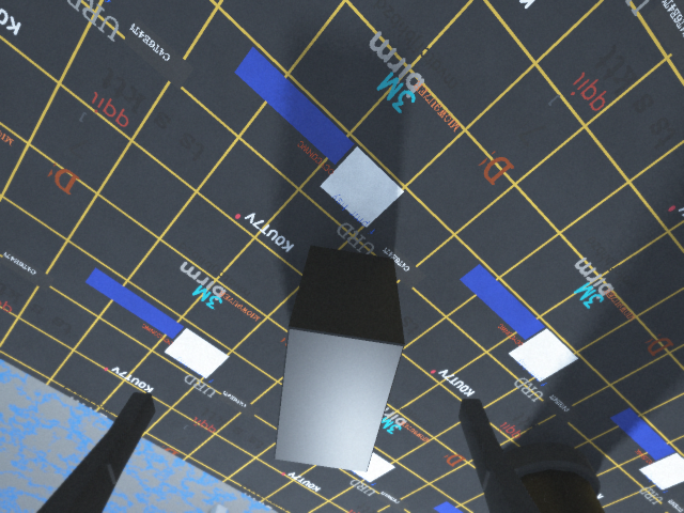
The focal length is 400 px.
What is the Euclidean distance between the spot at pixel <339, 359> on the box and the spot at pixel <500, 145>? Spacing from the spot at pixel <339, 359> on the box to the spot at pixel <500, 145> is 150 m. About 150 mm, going by the photo. Is 150 m a typo?
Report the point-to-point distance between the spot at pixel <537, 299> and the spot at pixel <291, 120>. 202 mm
